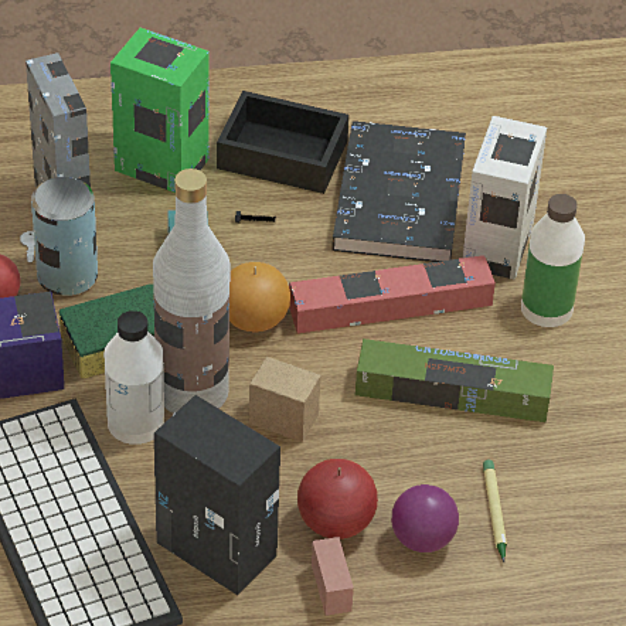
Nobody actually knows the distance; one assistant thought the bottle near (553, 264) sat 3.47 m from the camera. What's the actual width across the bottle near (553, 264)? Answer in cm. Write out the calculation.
Distance from the camera: about 249.6 cm
Edge pixels: (527, 256), (579, 264)
Apparent span = sqrt((579 - 527)^2 + (264 - 256)^2) = 53 px
Focal length: about 2380 px
Actual span = distance from the camera * apparent span / focal length = 249.6 * 53 / 2380 = 5.6 cm
